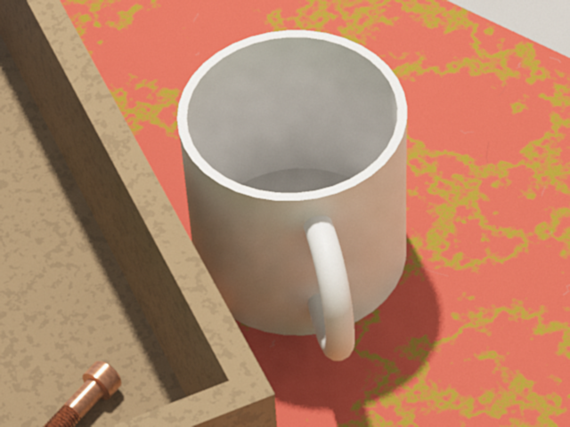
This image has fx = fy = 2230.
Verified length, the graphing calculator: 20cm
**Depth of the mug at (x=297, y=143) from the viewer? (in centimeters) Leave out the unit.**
83.6

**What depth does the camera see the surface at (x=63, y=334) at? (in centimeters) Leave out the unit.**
80.2

